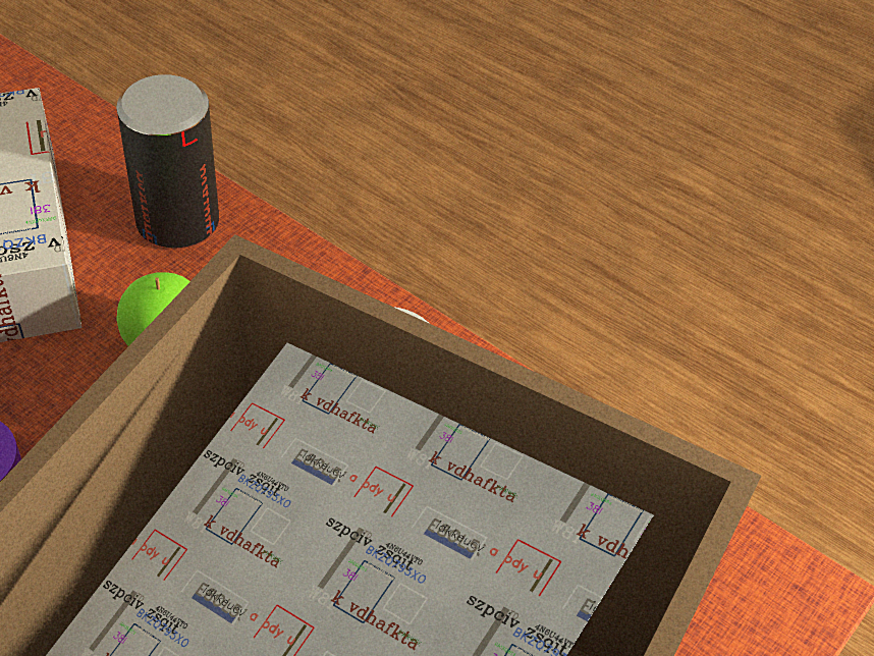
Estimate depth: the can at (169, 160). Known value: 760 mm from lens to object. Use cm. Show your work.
Depth = 76.0 cm (your figure)
So the depth is 76.0 cm.
